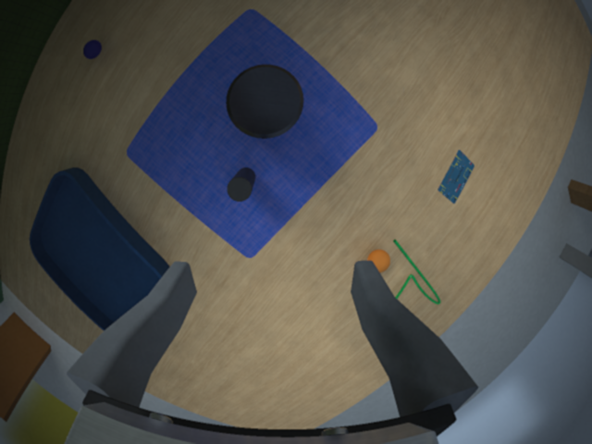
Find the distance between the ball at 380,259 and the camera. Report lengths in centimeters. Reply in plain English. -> The ball at 380,259 has a depth from the camera of 37.2 centimetres.
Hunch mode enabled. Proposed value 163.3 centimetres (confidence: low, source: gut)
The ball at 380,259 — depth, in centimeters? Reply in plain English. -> The ball at 380,259 sits 37.2 centimetres from the camera.
